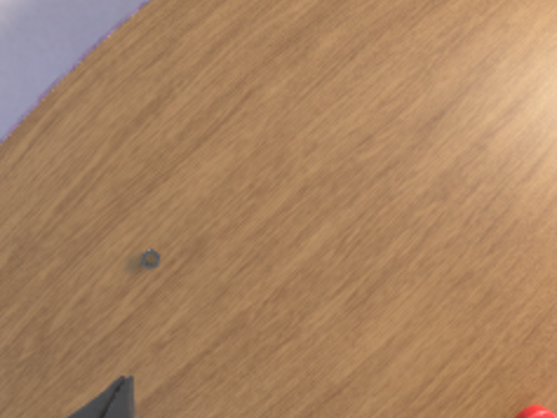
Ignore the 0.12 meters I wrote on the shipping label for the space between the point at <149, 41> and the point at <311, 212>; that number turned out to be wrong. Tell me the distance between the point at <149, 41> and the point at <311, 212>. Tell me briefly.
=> Somewhere around 0.221 meters.
